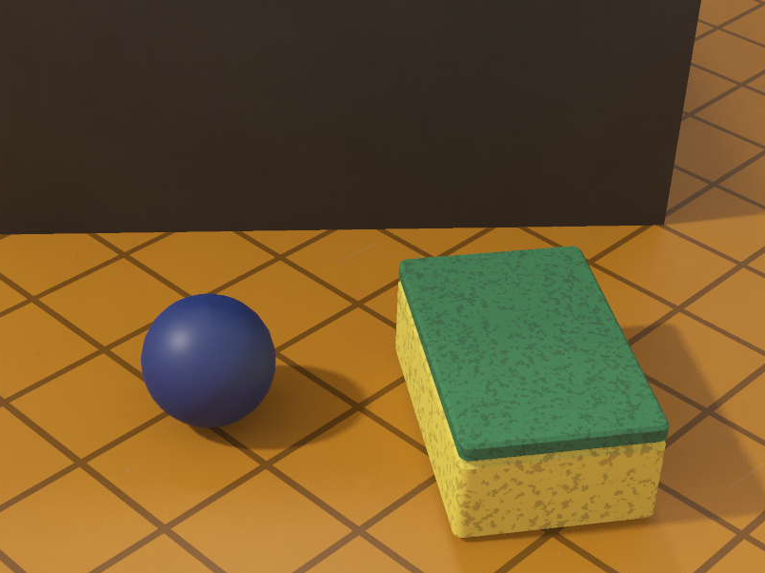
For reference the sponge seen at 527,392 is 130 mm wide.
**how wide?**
Based on your figure, 130 mm.

